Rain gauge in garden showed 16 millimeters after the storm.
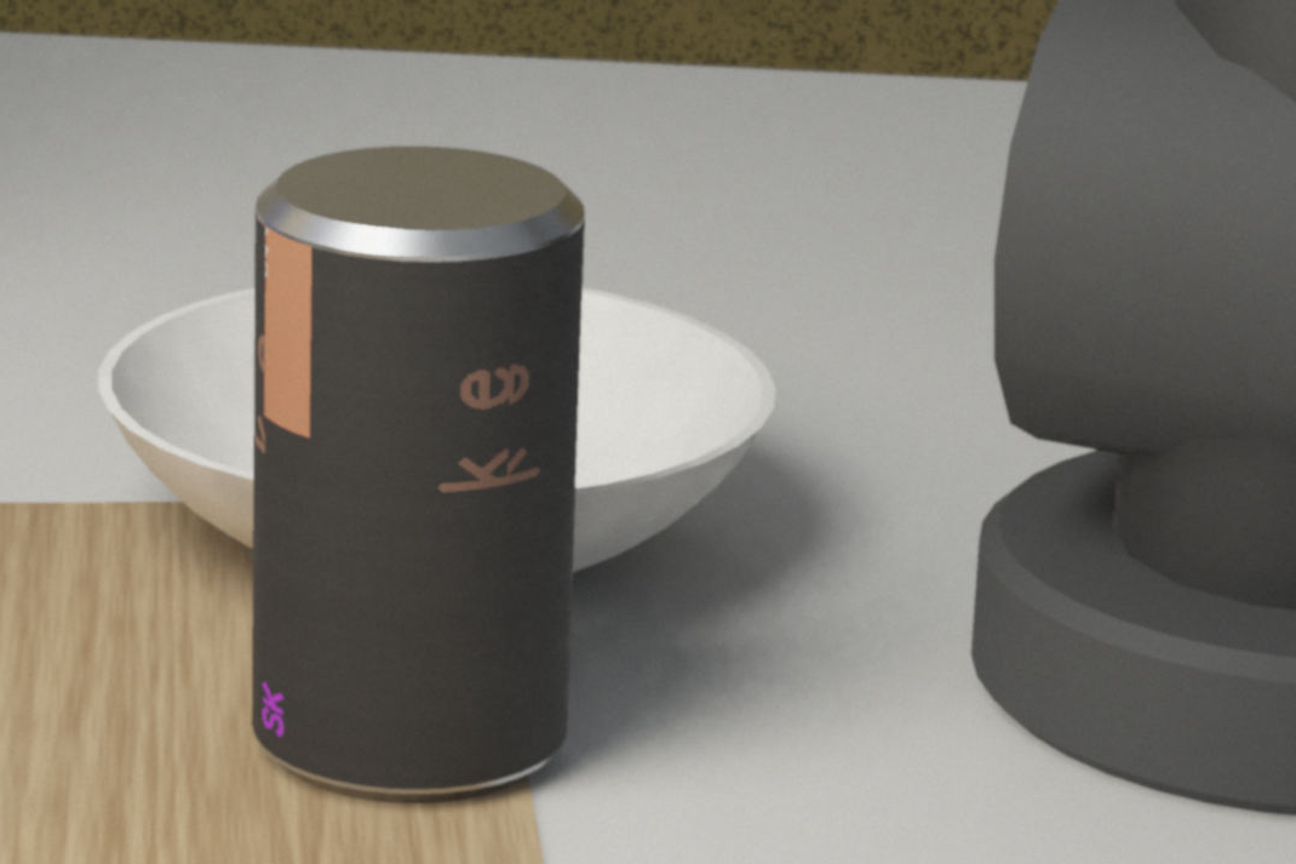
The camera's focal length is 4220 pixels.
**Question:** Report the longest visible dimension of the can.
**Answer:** 134 millimeters

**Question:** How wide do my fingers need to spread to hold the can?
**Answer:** 65 millimeters

